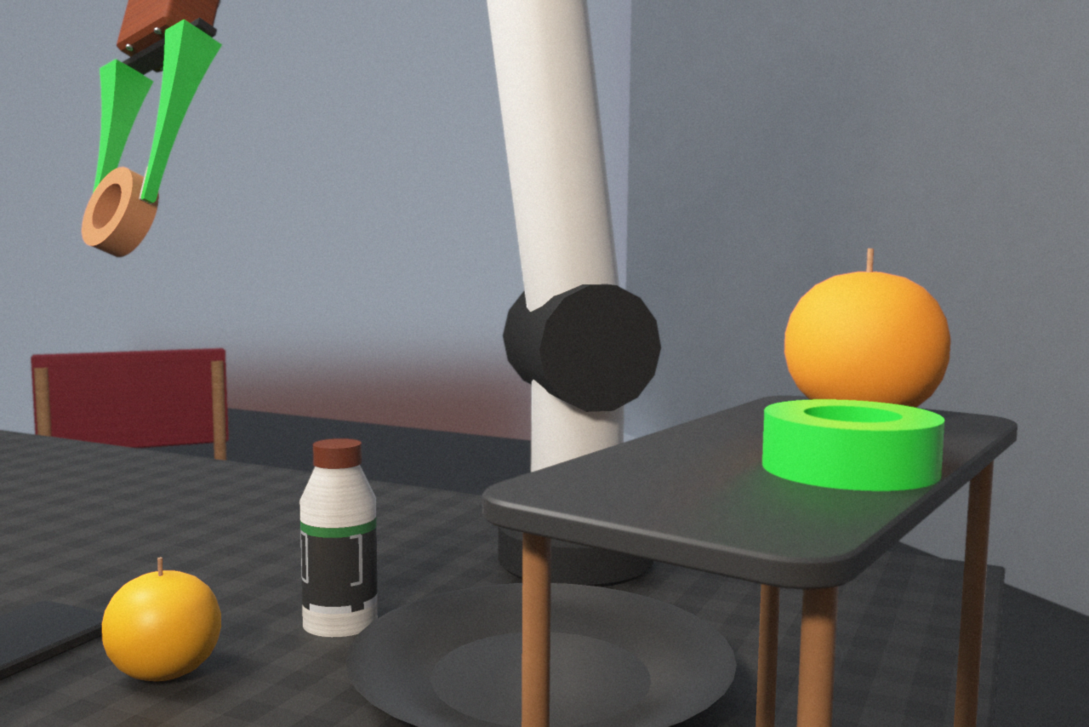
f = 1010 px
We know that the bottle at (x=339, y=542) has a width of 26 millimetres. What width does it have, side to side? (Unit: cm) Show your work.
Physical size = 2.6 cm (given)
No estimate is needed, so the answer is 2.6 cm.
